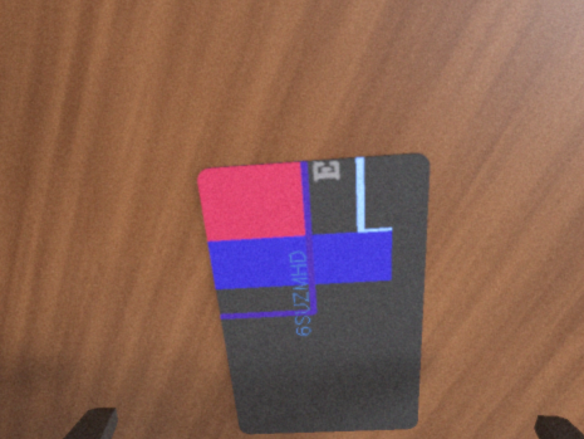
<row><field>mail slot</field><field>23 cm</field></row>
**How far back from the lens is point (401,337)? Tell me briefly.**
Point (401,337) has a depth from the camera of 12.3 cm.

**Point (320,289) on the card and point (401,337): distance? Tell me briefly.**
A string stretched from point (320,289) on the card to point (401,337) would measure 2.7 cm.

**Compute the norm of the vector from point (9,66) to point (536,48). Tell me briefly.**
A string stretched from point (9,66) to point (536,48) would measure 11.2 cm.

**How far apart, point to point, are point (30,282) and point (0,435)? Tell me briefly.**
In the real scene, point (30,282) and point (0,435) are separated by 6.2 cm, point to point.

